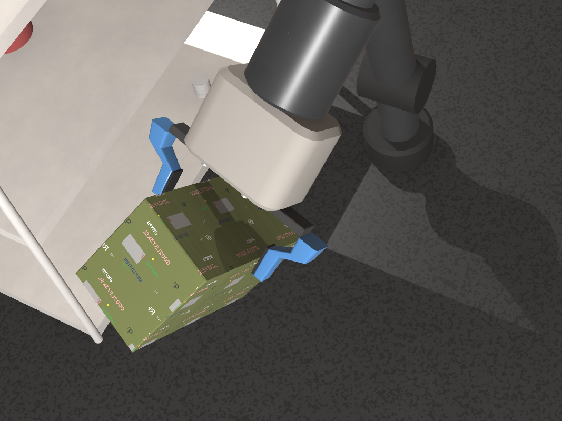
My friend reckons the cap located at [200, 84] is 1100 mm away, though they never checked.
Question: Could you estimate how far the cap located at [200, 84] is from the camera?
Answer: 1064 mm

